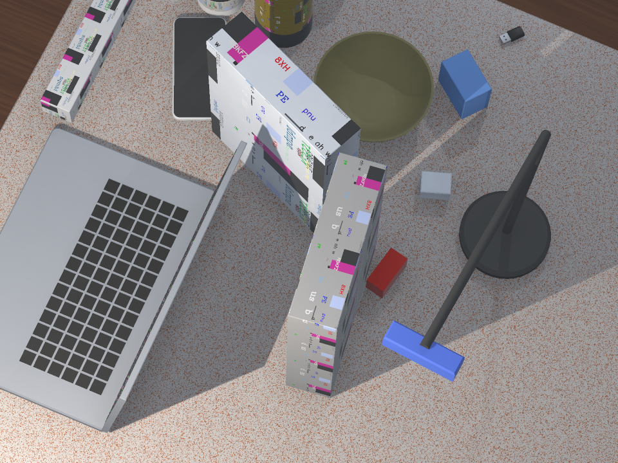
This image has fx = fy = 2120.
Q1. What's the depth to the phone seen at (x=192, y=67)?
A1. 2.76 m.

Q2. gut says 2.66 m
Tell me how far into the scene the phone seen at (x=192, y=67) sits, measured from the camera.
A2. 2.76 m.

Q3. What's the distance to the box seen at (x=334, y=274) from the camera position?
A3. 2.37 m.

